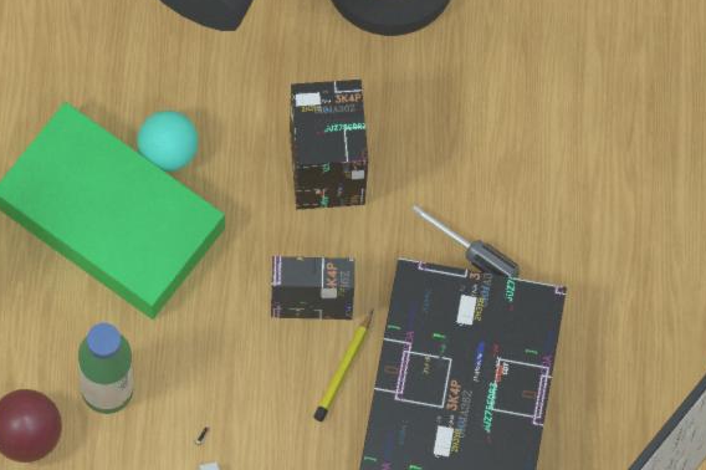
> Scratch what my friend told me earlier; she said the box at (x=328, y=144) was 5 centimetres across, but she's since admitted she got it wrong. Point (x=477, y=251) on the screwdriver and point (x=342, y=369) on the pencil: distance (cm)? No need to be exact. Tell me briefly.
My estimate is 17 centimetres.
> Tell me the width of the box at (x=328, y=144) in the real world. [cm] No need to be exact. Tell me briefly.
Somewhere near 7 centimetres.
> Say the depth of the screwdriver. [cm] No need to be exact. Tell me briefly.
I'd say 465 centimetres.
